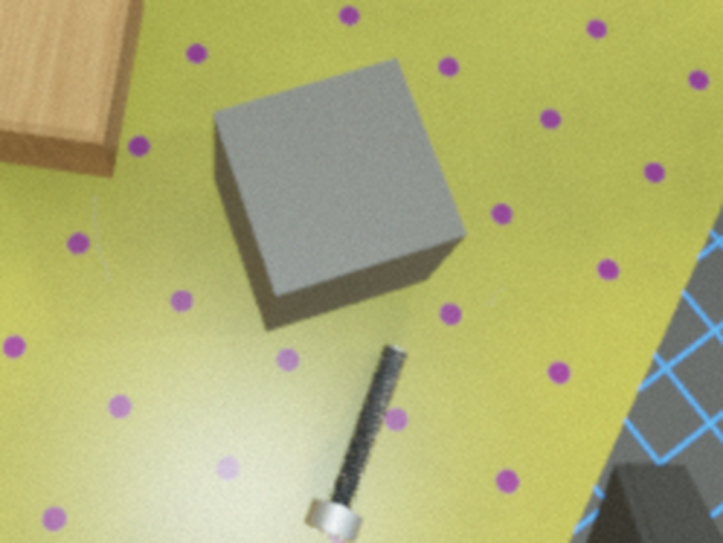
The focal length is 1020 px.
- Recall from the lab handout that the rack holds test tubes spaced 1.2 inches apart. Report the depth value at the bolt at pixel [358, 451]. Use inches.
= 7
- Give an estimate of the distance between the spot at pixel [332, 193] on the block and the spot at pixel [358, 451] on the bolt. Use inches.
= 1.8
